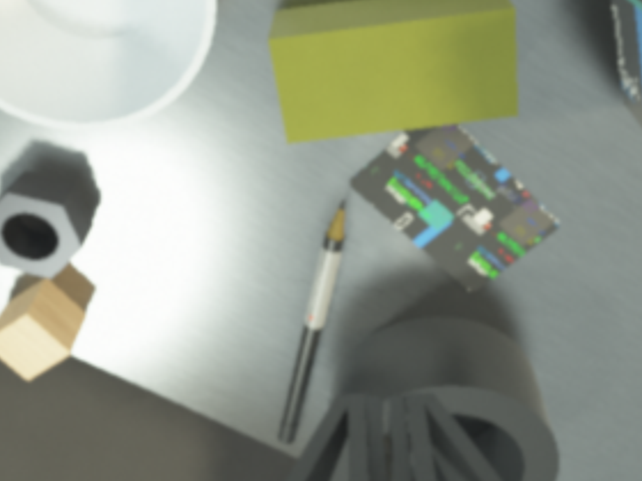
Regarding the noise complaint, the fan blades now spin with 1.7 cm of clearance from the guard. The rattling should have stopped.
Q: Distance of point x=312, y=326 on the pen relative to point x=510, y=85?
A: 15.5 cm
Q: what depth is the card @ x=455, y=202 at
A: 35.2 cm
